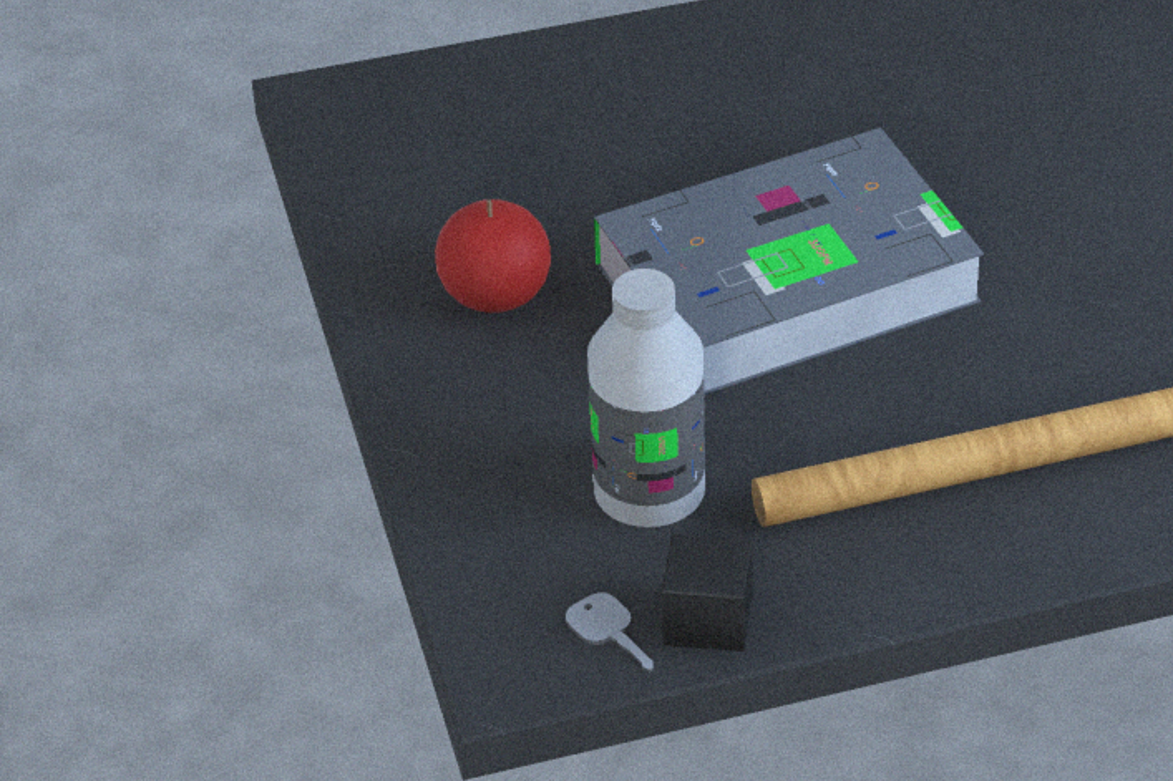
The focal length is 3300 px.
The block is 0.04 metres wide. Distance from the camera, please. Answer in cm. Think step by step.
Physical span: about 4.0 cm, as given
Endpoints: (662, 589), (750, 595)
Span in pixels = sqrt((750 - 662)^2 + (595 - 589)^2) = 88 px
Distance = focal length * physical span / span in pixels = 3300 * 4.0 / 88 = 150.0 cm
